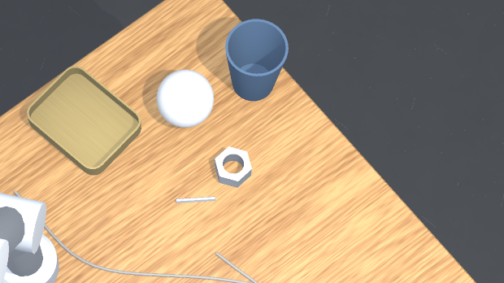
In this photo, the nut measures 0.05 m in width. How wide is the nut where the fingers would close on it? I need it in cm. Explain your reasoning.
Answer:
Actual size ≈ 5.0 cm (as stated)
No estimate is needed, so the answer is 5.0 cm.
